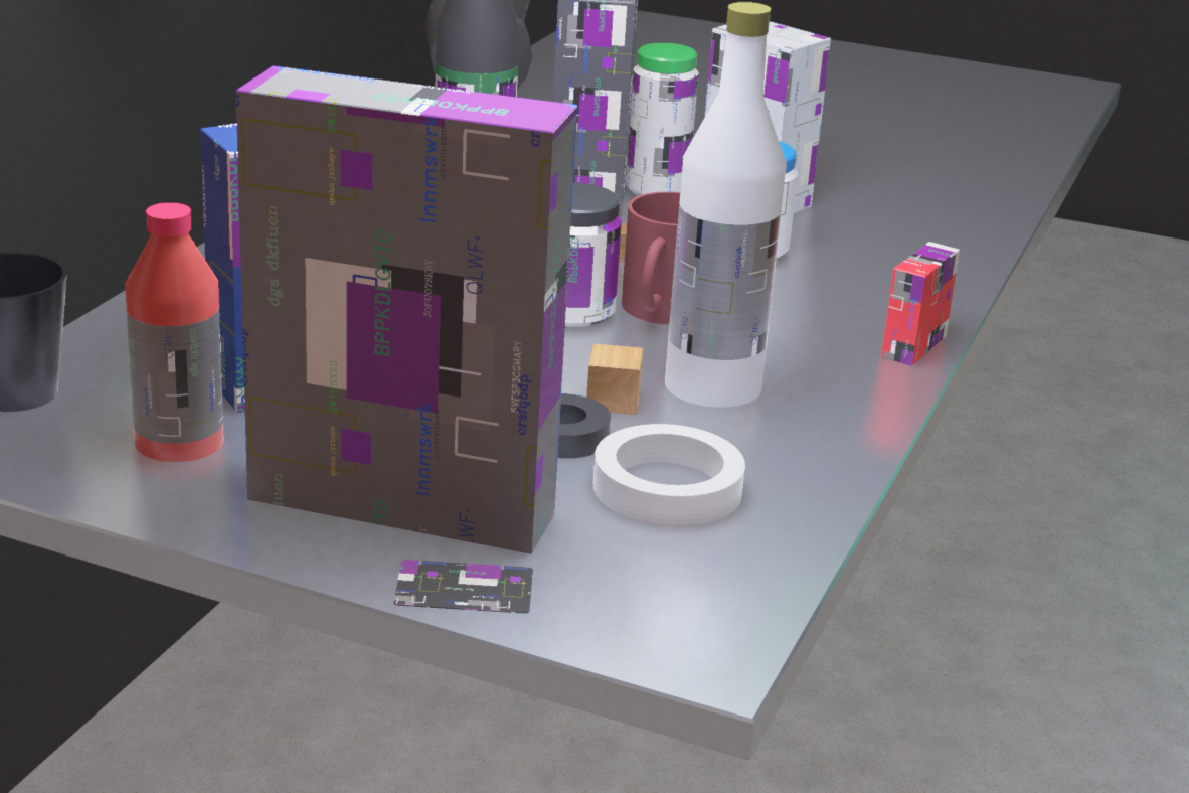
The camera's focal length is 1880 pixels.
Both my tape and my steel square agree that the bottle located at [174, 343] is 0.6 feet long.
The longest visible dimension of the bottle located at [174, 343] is 0.6 feet.
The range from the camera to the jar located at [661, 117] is 5.8 feet.
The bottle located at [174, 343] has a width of 0.2 feet.
